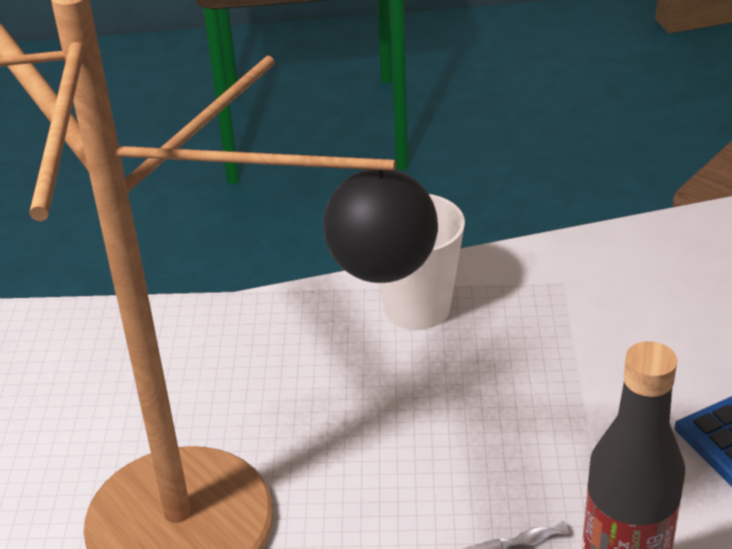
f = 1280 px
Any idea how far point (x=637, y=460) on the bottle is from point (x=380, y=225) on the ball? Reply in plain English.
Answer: Straight line: 0.226 m.
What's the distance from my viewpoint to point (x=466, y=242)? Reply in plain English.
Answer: 2.658 m, roughly.
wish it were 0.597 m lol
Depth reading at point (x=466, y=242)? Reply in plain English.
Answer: Point (x=466, y=242) sits about 2.658 m away.
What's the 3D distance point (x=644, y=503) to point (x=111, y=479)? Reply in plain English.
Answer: I get 0.421 m.
